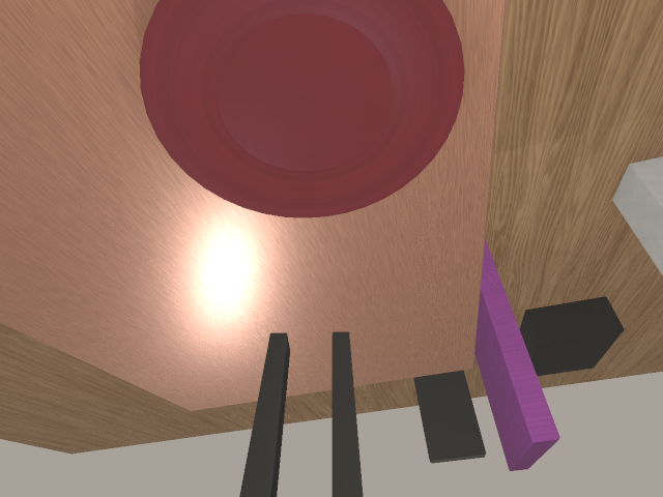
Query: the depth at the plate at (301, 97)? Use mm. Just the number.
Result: 344
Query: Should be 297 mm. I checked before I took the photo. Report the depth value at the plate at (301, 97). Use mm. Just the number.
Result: 297
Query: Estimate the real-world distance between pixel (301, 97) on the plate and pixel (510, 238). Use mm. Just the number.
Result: 1654
